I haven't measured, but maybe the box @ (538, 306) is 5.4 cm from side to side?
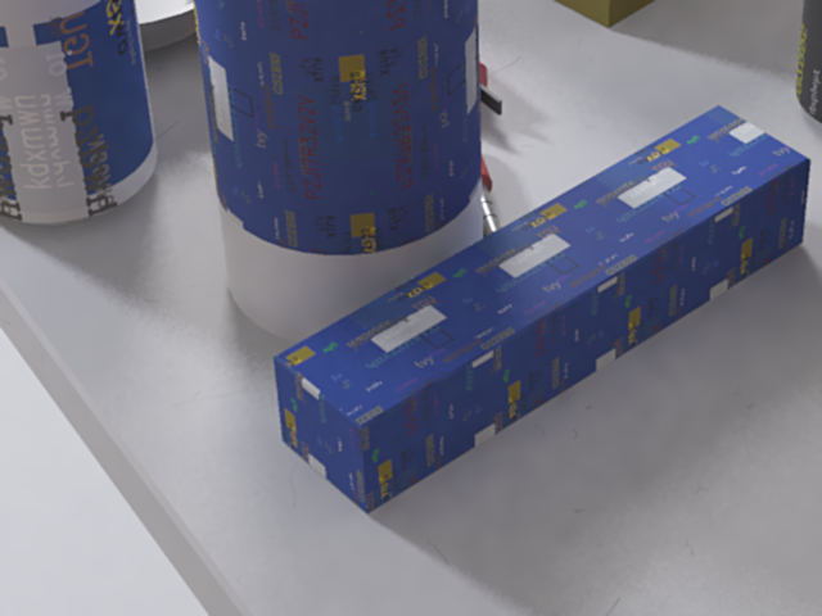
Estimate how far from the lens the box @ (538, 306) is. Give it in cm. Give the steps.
Real span ≈ 5.5 cm
Opposite edges: (501, 227), (592, 373)
Span in the image = √((592 - 501)² + (373 - 227)²) = 172 px
Focal length ≈ 2180 px
Distance = focal length × real span / span in the image = 2180 × 5.5 / 172 = 69.7 cm
